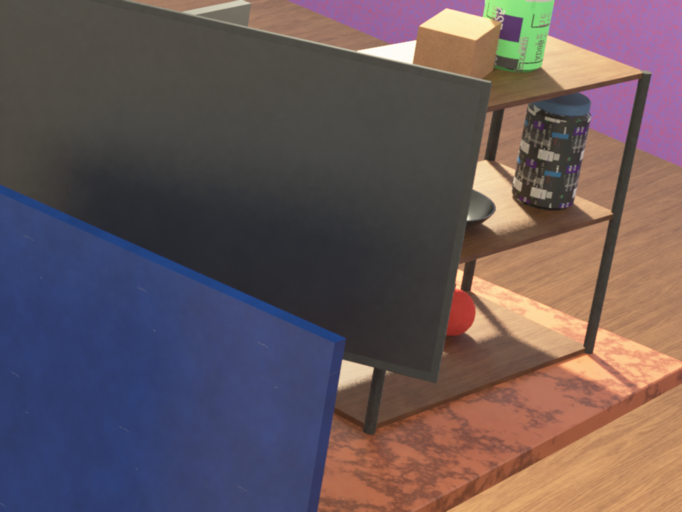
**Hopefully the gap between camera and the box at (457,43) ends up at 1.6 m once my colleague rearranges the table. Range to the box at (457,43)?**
~2.77 m

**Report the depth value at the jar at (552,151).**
~2.99 m

